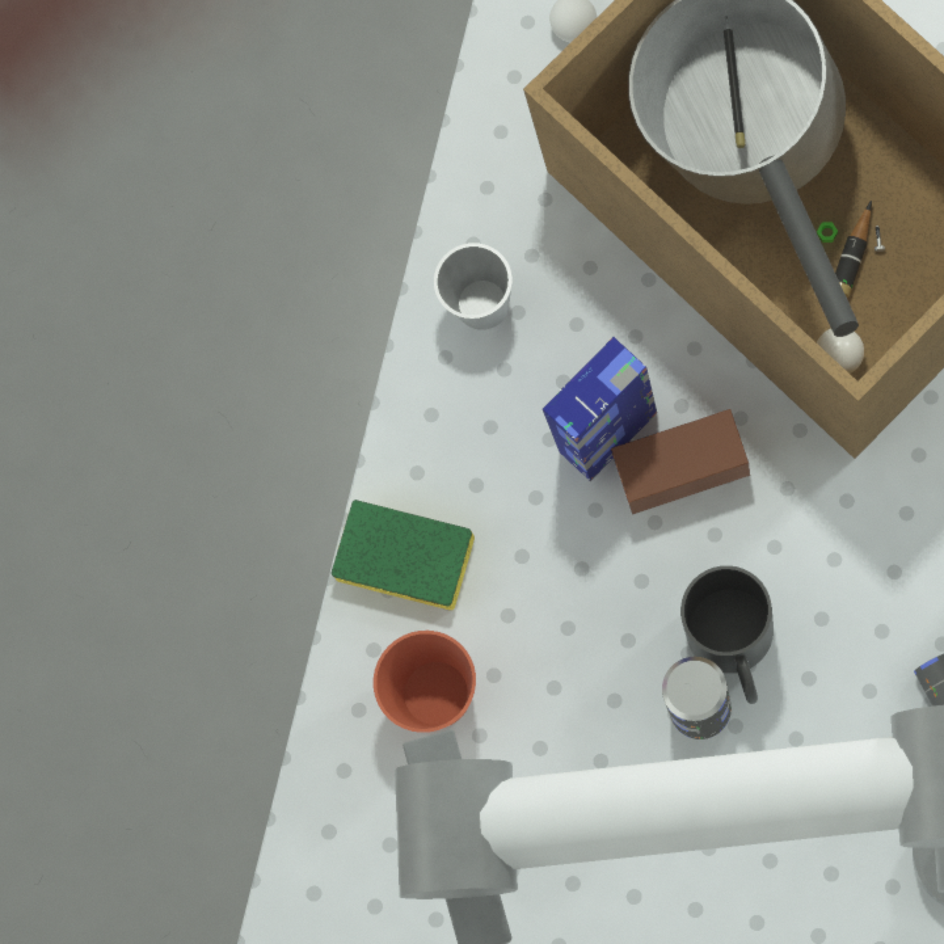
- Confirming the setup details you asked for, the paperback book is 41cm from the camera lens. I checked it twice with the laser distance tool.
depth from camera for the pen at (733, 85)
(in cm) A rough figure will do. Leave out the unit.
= 251
